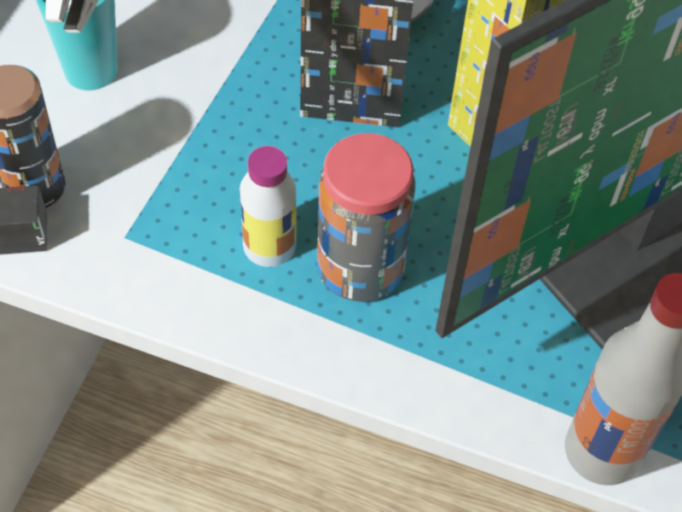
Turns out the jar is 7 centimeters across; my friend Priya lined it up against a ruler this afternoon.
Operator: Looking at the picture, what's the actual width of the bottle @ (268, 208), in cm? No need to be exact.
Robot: About 4 centimeters
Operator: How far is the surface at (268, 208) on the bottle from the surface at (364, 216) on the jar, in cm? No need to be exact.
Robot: About 9 centimeters
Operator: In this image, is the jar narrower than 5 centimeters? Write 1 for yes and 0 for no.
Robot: 0
